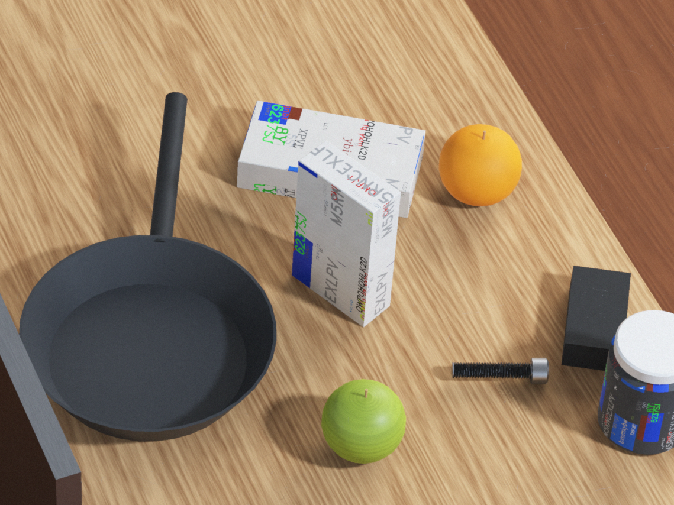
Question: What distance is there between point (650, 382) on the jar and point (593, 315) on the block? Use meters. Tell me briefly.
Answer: About 0.16m apart.

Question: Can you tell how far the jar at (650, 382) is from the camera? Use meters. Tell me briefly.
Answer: Its depth is about 2.69m.

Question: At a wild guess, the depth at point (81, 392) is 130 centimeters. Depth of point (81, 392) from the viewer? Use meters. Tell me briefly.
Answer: About 2.78m from the camera.

